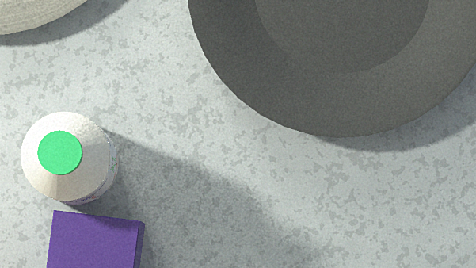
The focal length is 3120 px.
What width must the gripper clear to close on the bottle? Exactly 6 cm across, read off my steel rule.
6 cm
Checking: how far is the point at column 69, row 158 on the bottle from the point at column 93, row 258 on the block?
approximately 11 cm
